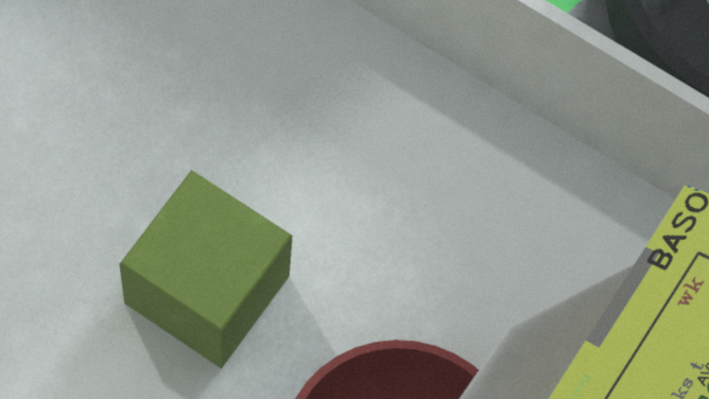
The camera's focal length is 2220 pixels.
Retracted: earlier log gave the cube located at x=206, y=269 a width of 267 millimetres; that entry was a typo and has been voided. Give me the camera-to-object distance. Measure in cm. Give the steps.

Actual size ≈ 5.2 cm
Edges: (147, 226), (265, 309)
Apparent size = √((265 − 147)² + (309 − 226)²) = 144 px
Distance = focal length × actual size / apparent size = 2220 × 5.2 / 144 = 80.2 cm
